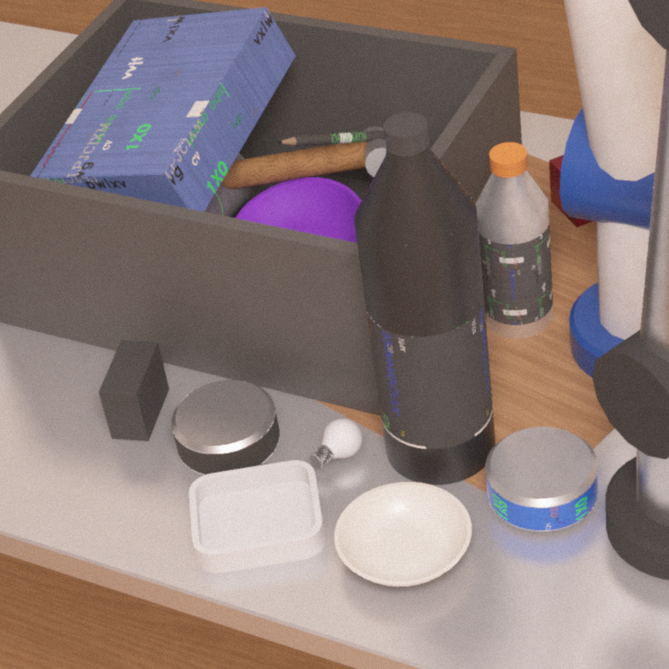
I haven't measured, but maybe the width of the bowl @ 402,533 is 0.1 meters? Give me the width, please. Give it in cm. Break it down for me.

Distance ≈ 134.2 cm
Opposite edges: (334, 534), (470, 534)
Size in the image = 470 - 334 = 136 px
Focal length ≈ 1790 px
Real size = distance × size in the image / focal length = 134.2 × 136 / 1790 = 10.2 cm
